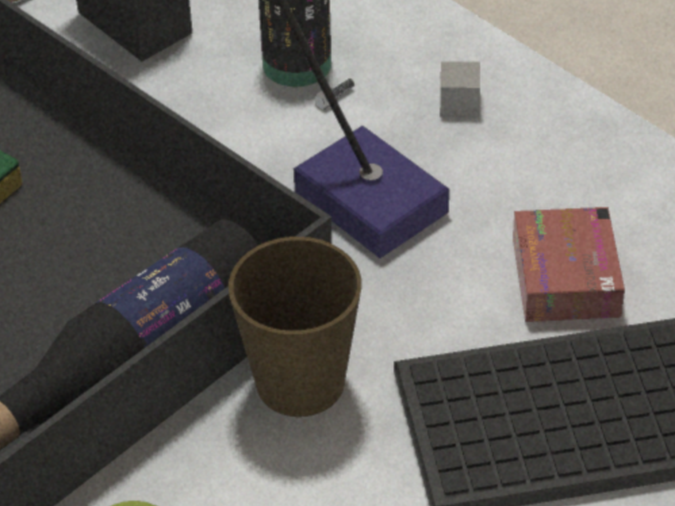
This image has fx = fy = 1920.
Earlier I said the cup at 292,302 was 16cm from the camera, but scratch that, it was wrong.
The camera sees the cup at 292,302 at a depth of 132cm.
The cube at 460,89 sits 150cm from the camera.
